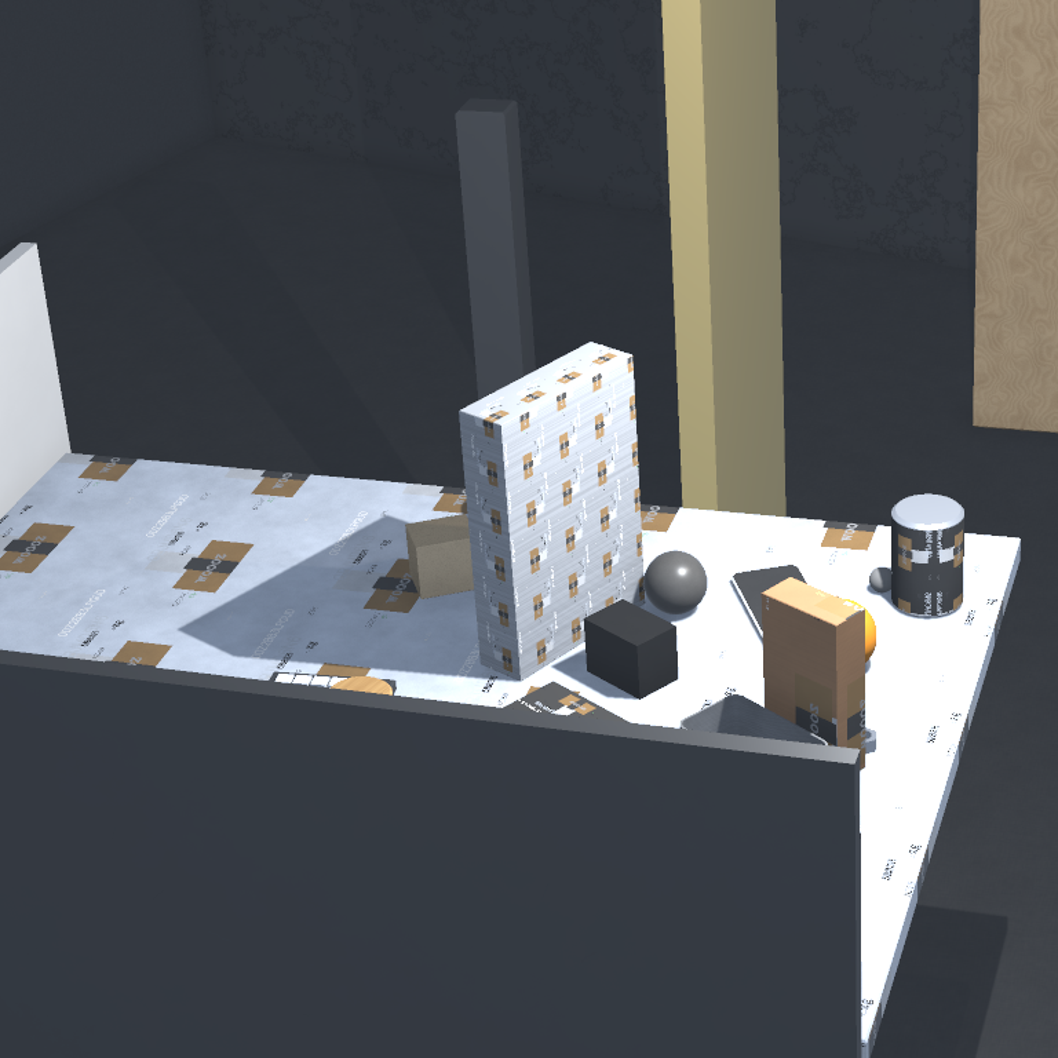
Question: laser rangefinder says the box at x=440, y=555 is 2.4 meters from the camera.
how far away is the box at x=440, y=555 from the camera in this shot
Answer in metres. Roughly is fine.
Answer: 2.4 meters

